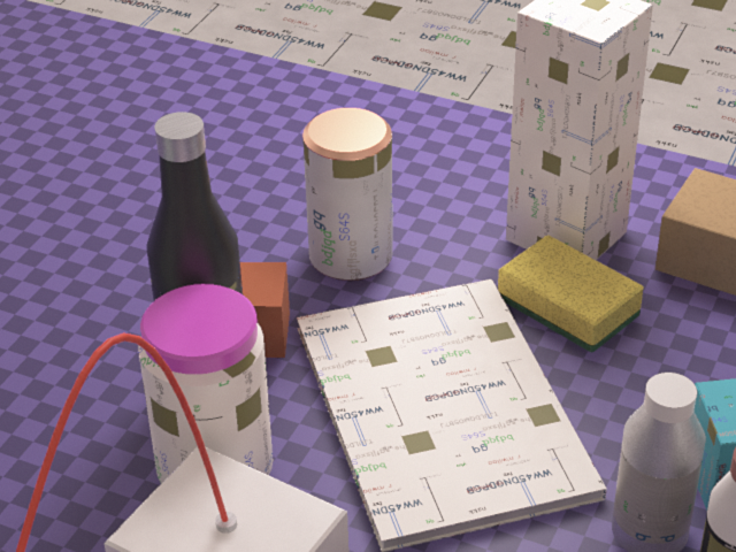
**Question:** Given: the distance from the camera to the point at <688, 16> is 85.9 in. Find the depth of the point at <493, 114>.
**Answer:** about 40.6 in

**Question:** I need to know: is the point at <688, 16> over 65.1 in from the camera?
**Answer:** yes

